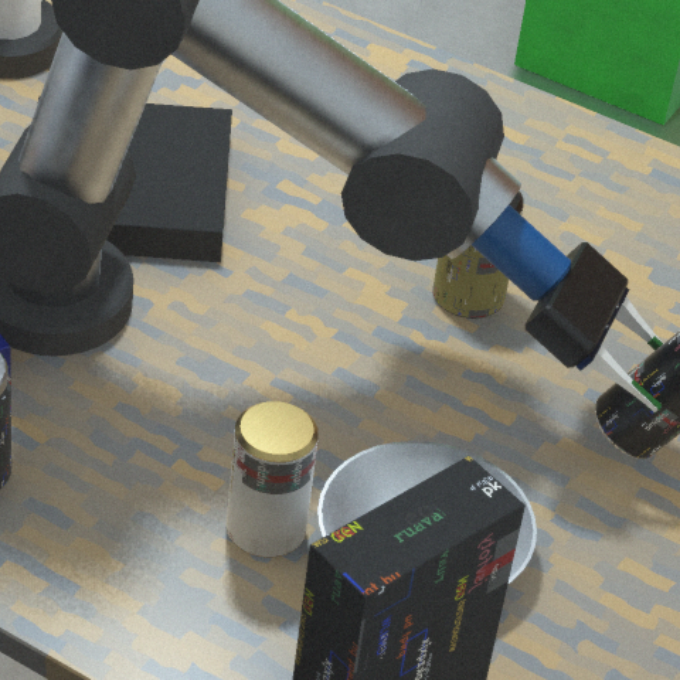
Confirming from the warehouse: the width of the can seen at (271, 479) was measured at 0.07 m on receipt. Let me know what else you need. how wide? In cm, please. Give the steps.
Physical size ≈ 7.0 cm (given)
So the width is 7.0 cm.
